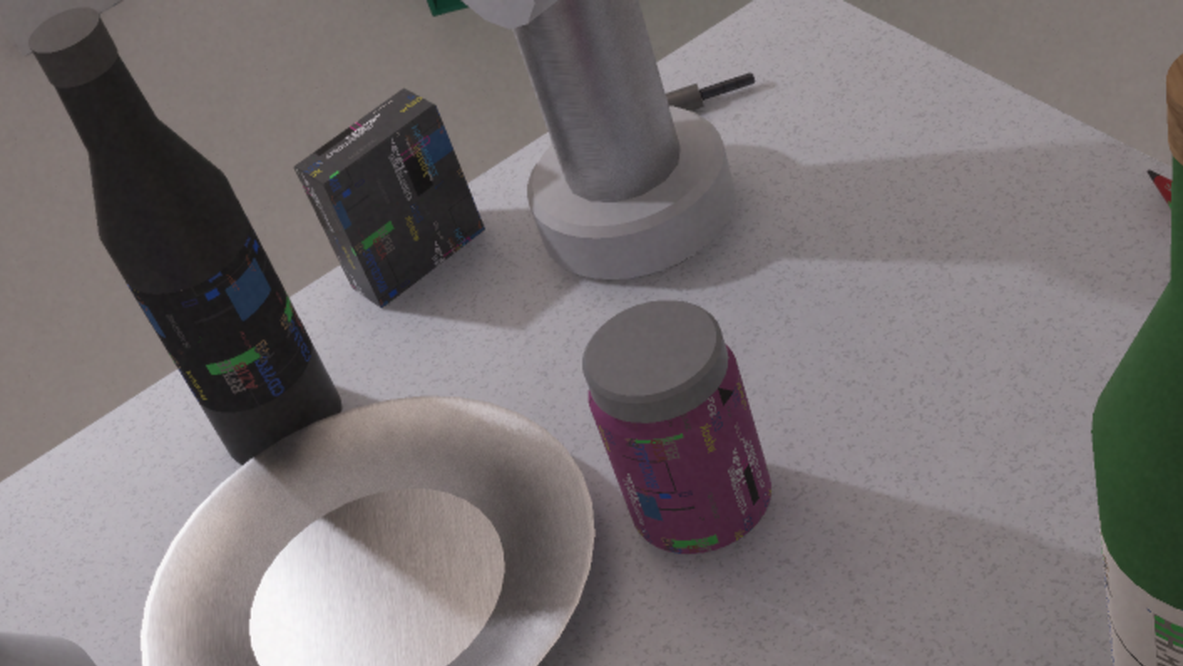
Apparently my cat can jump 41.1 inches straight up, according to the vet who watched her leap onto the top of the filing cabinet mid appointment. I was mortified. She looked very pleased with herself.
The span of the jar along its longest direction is 4.1 inches.
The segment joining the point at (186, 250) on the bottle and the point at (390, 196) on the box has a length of 5.9 inches.
